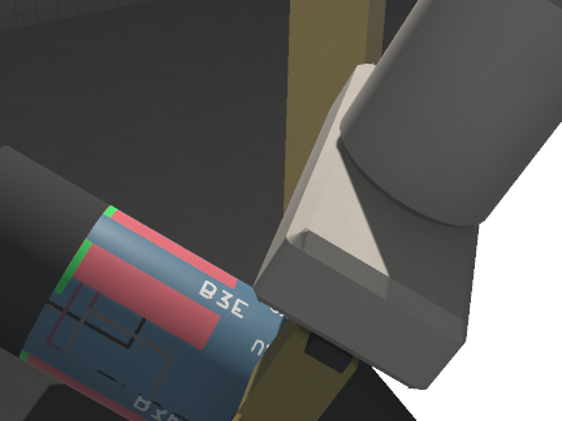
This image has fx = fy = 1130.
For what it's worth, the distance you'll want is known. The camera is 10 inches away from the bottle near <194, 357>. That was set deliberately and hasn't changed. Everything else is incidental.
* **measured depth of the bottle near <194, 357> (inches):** 10
